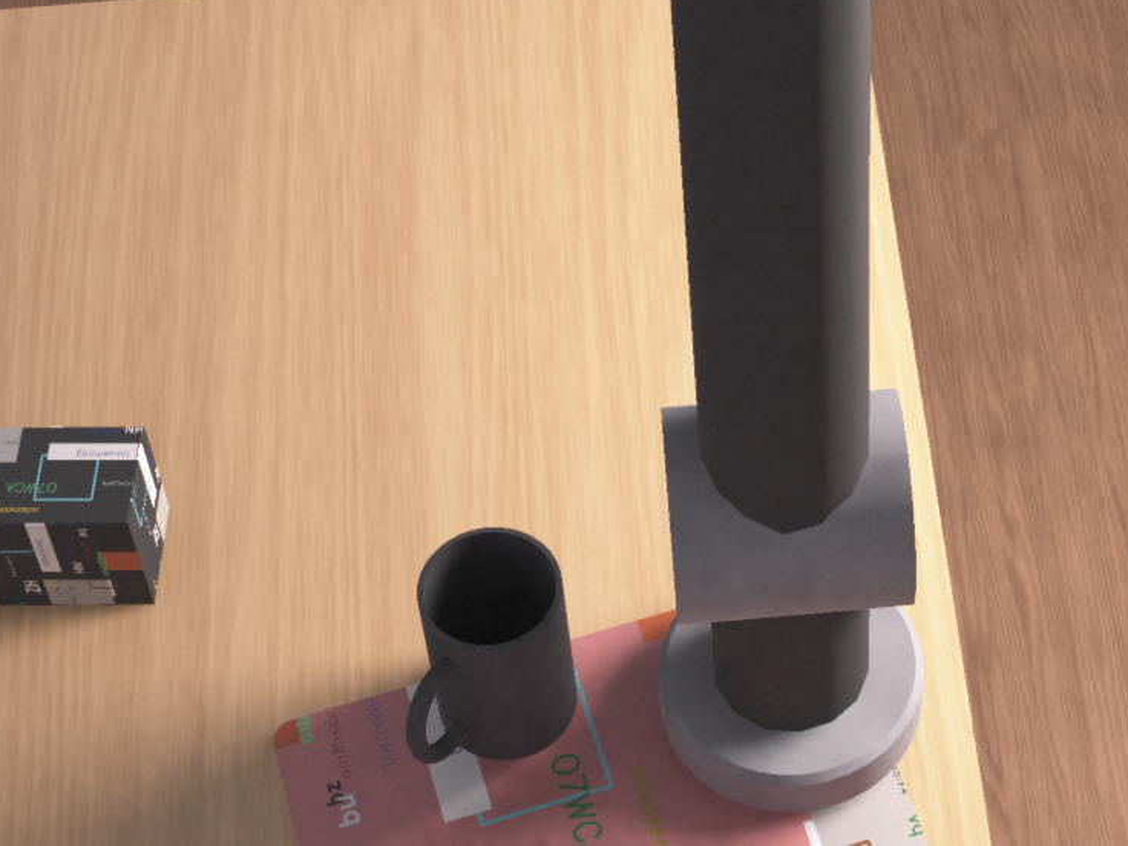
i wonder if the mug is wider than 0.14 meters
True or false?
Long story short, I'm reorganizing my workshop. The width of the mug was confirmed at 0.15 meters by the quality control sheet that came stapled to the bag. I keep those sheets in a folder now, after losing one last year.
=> True
